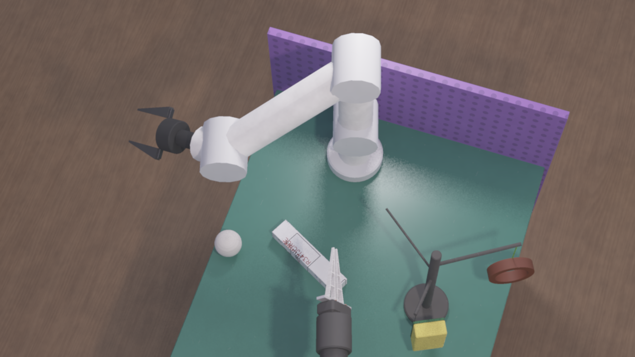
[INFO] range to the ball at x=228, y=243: 9.5 ft
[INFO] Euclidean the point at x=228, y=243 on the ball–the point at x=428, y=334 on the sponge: 1.8 ft
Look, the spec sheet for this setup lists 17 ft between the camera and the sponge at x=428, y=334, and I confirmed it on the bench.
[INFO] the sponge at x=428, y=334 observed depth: 17 ft
